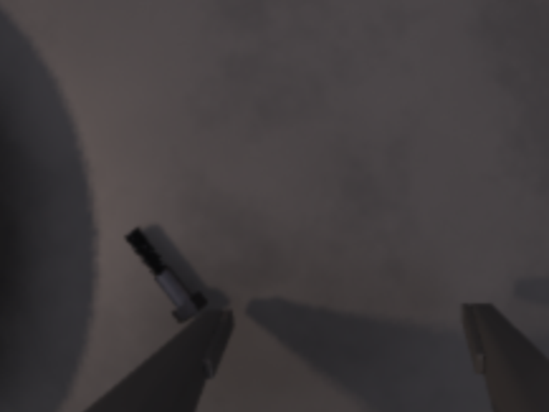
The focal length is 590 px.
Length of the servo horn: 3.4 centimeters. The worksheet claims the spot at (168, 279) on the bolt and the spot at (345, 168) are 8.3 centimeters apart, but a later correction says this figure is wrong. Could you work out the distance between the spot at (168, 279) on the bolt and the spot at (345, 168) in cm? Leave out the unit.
6

